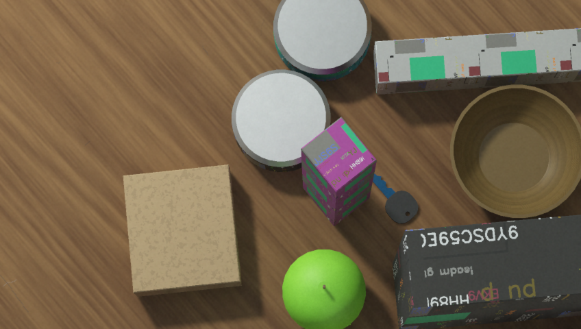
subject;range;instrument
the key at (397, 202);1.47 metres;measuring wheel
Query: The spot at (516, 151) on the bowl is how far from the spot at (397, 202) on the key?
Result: It comes to 0.11 metres.
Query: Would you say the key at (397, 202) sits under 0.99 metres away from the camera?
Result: no
